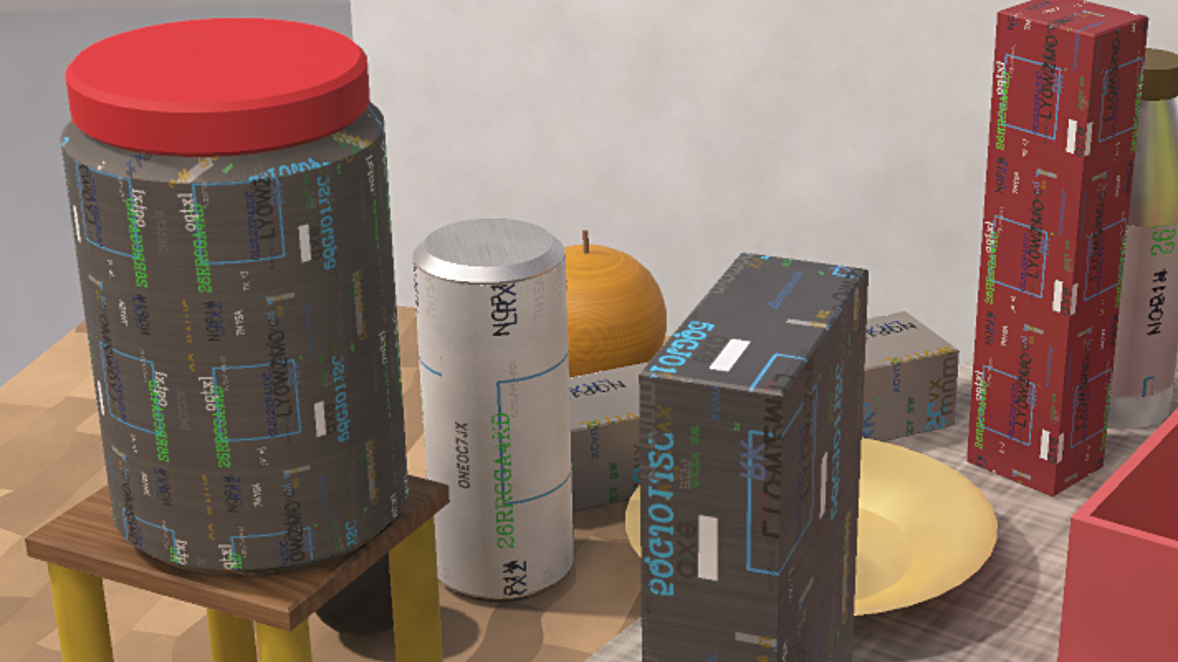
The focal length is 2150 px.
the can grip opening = 51mm
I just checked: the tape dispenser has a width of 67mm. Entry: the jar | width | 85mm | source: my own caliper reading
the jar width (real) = 85mm
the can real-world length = 140mm
